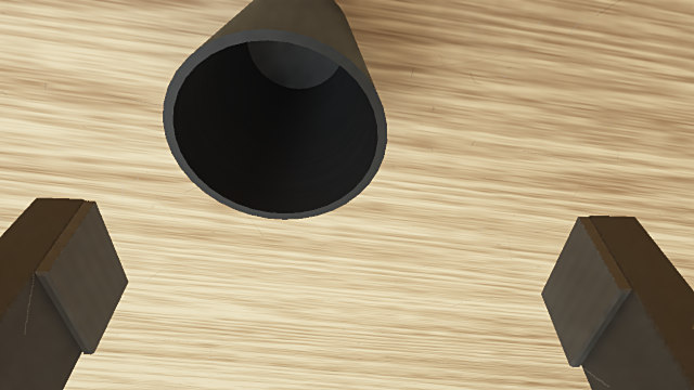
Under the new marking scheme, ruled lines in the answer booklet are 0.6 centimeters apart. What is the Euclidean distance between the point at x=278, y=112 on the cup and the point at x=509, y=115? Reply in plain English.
The segment joining the point at x=278, y=112 on the cup and the point at x=509, y=115 has a length of 11.4 centimeters.
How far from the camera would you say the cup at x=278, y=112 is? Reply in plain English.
Relative to the camera, the cup at x=278, y=112 sits at a depth of 19.9 centimeters.
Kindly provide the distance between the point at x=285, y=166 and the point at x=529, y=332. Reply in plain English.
Going straight from the point at x=285, y=166 to the point at x=529, y=332 covers 26.4 centimeters.
